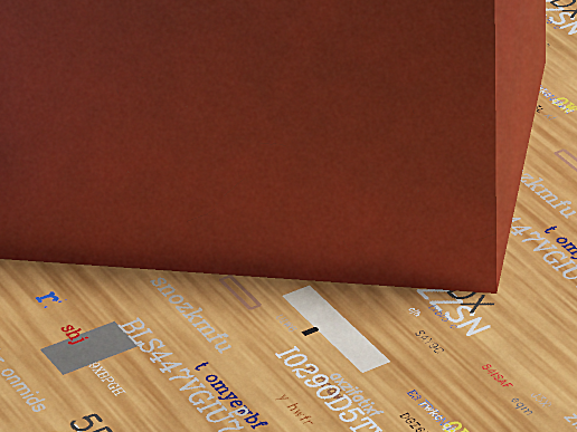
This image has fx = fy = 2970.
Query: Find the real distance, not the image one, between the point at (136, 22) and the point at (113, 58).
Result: about 0.02 m
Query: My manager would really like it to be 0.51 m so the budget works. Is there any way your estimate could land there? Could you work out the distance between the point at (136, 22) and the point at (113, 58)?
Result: about 0.02 m
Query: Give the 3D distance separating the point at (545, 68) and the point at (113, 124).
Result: about 0.27 m
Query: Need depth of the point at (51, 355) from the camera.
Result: about 1.31 m
